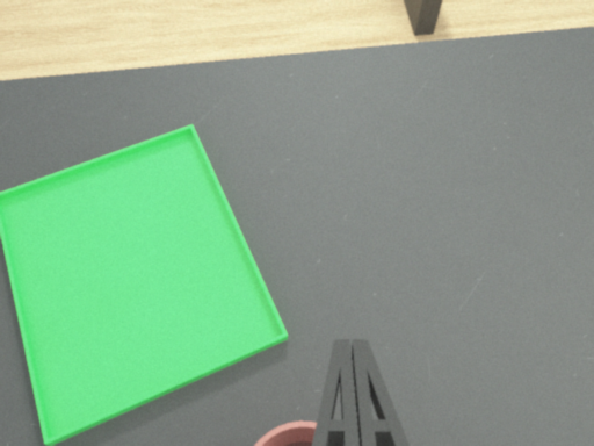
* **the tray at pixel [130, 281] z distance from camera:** 430 millimeters
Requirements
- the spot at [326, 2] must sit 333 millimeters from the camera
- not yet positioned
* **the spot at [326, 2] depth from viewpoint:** 1855 millimeters
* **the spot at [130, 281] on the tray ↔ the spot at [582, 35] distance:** 522 millimeters
